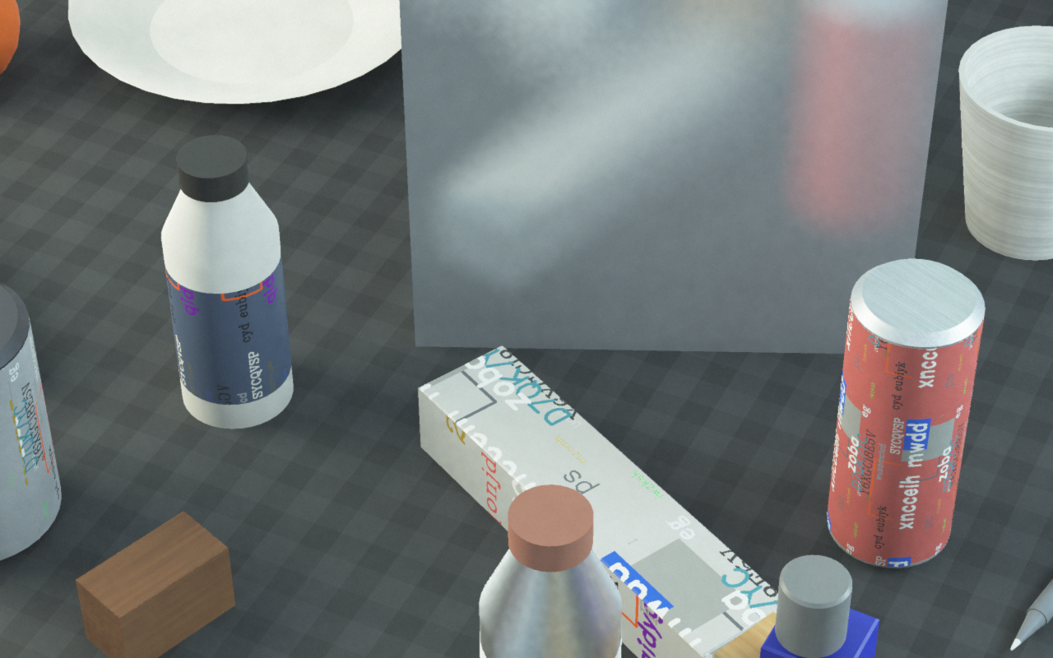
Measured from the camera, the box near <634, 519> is 1022 millimetres away.
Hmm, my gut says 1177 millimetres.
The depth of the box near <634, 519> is 1022 millimetres.
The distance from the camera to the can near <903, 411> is 987 millimetres.
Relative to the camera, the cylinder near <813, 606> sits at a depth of 851 millimetres.
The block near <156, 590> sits 997 millimetres from the camera.
